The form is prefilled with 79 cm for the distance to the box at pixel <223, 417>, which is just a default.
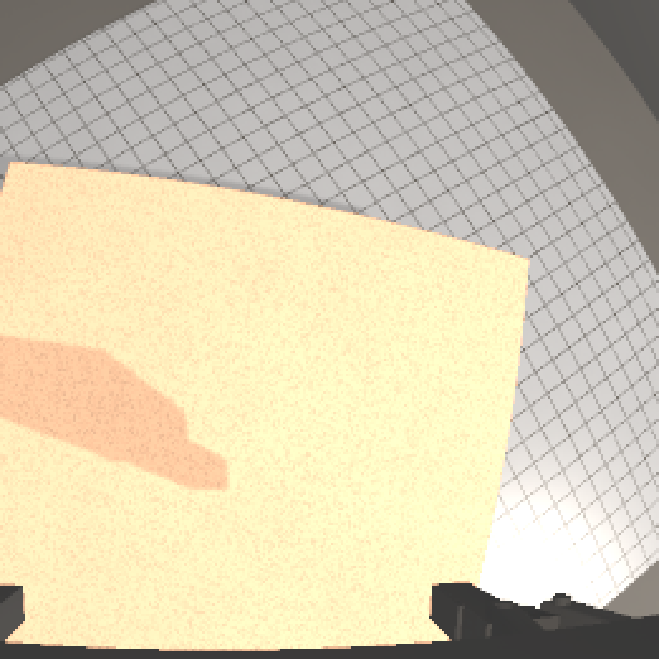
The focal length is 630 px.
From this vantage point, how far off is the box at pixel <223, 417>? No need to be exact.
~22 cm
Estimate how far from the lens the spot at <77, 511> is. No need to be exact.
~20 cm
